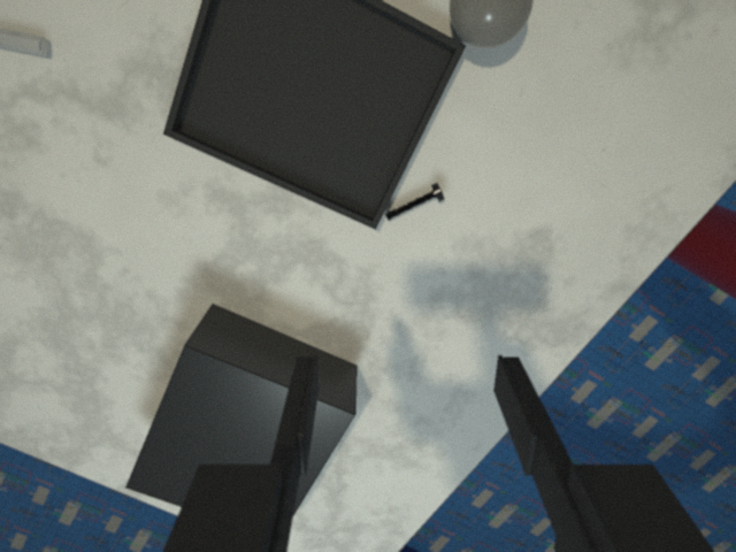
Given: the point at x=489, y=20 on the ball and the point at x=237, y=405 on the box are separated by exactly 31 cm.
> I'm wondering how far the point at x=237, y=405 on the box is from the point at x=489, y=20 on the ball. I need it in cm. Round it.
31 cm
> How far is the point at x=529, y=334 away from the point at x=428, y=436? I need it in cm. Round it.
around 14 cm
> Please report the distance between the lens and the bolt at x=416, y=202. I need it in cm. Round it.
around 36 cm
